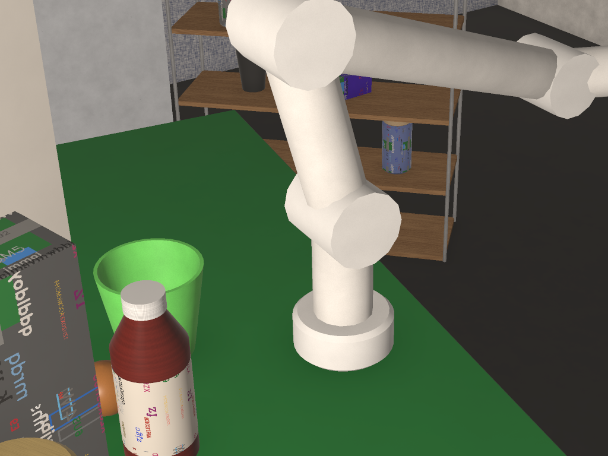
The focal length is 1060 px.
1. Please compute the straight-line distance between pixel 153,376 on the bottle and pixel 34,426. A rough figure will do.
approx. 0.09 m
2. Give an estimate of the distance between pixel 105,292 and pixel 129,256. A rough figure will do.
approx. 0.06 m
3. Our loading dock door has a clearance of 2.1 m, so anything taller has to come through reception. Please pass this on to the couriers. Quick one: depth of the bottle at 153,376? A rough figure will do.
approx. 0.72 m
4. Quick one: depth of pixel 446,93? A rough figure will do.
approx. 2.58 m
